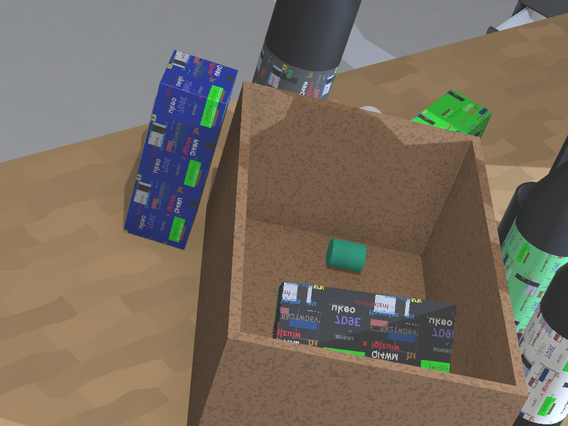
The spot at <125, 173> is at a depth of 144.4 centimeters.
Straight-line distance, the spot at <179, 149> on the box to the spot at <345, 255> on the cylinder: 22.7 centimeters.
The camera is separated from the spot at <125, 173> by 144.4 centimeters.
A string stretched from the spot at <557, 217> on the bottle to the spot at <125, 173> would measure 48.9 centimeters.
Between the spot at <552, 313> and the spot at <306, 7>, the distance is 43 centimeters.
